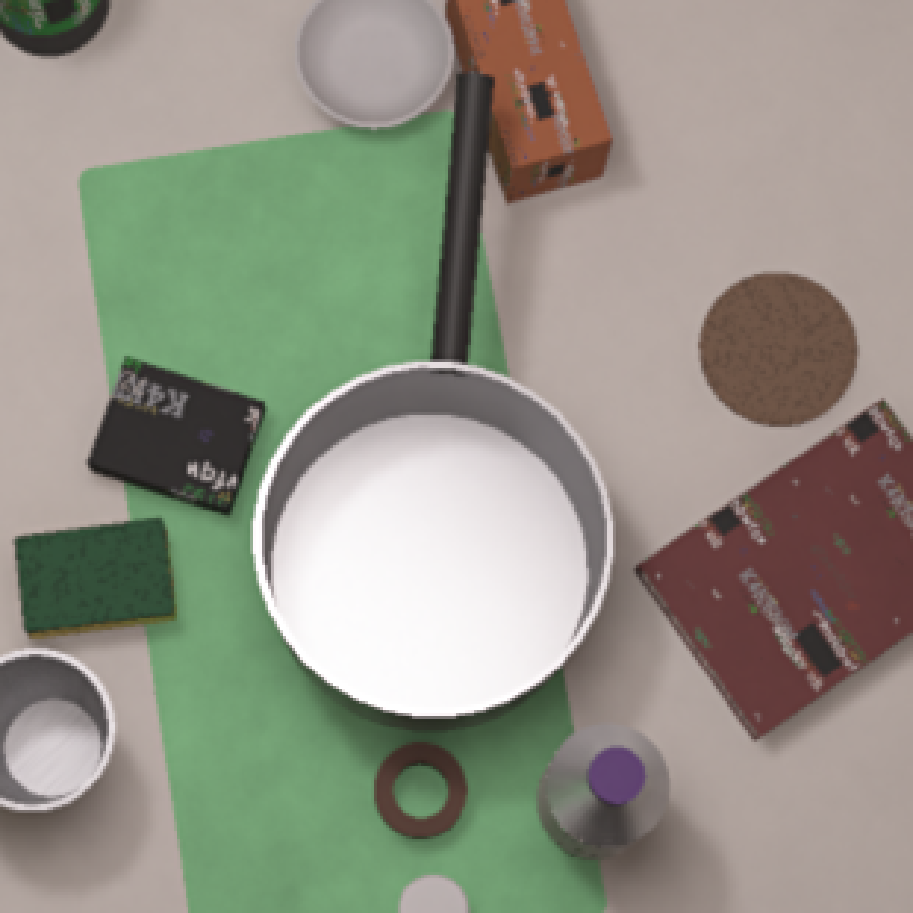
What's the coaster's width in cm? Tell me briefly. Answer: Probably around 9 centimetres.
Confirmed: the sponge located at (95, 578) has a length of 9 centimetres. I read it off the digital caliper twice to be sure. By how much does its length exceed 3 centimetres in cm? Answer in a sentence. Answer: Going by the figure you gave, it's 6 centimetres.
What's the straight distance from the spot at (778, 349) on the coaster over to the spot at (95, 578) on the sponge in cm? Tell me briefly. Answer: 44 centimetres
